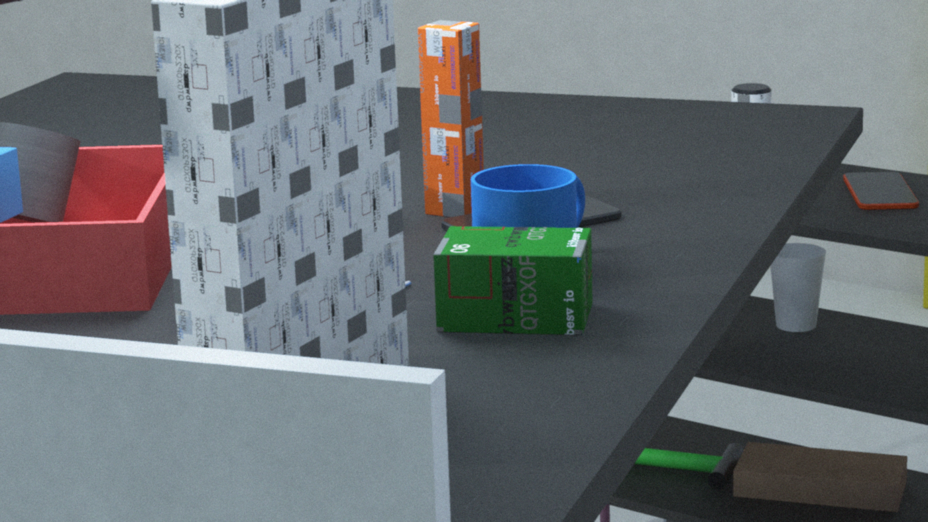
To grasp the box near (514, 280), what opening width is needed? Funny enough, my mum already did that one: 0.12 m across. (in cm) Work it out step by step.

Actual span = 12.0 cm (from the question)
No estimate is needed, so the answer is 12.0 cm.
